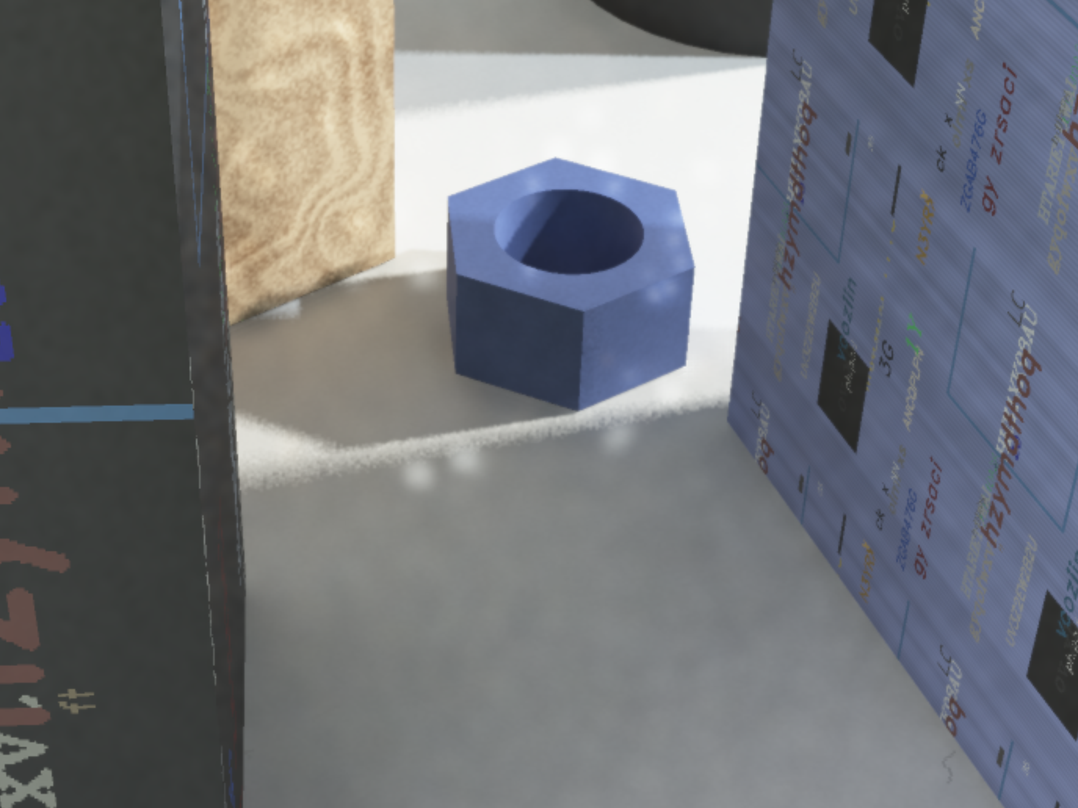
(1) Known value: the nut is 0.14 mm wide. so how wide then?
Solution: About 33 mm, going by the photo. Is 0.14 mm a typo?
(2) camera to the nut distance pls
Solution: 316 mm
